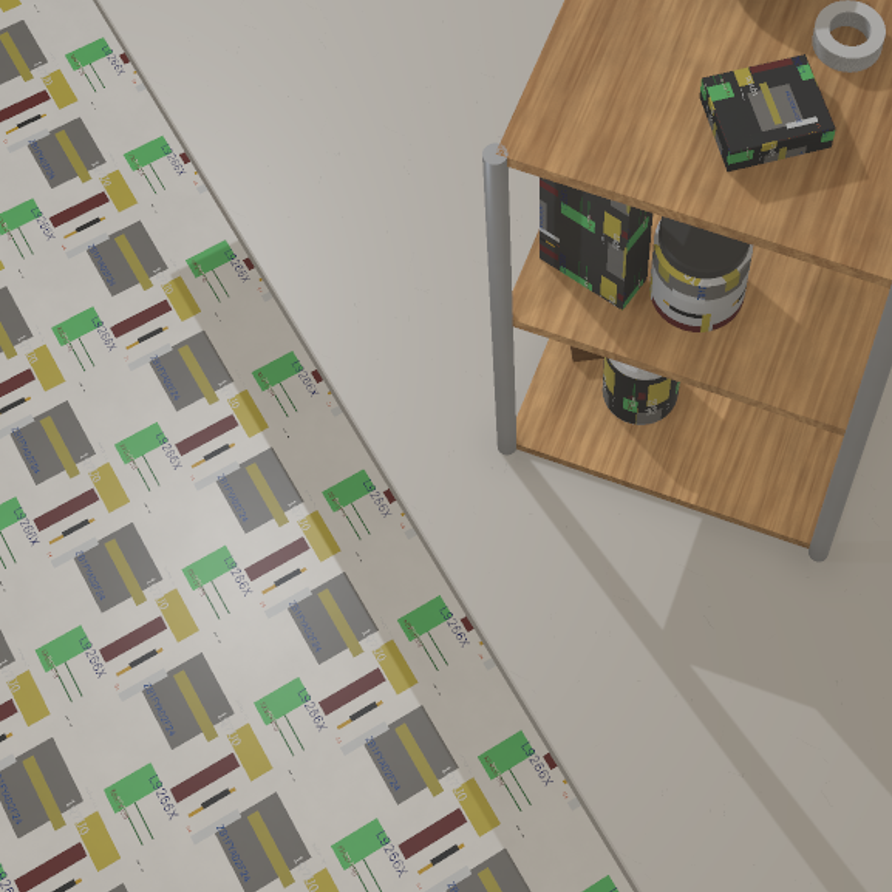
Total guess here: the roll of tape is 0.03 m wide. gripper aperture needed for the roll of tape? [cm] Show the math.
Distance from the camera ~ 152.5 cm
Opposite edges: (814, 29), (882, 43)
Size in the image = sqrt((882 - 814)**2 + (43 - 29)**2) = 69 px
Focal length ~ 2020 px
Physical size = distance from the camera * size in the image / focal length = 152.5 * 69 / 2020 = 5.2 cm
